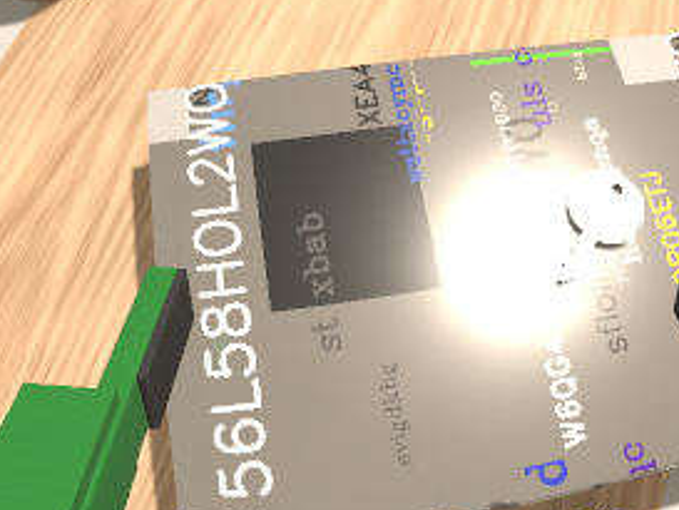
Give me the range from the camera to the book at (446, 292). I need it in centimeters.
24.4 cm
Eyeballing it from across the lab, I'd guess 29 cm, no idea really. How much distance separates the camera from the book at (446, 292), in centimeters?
24.4 cm
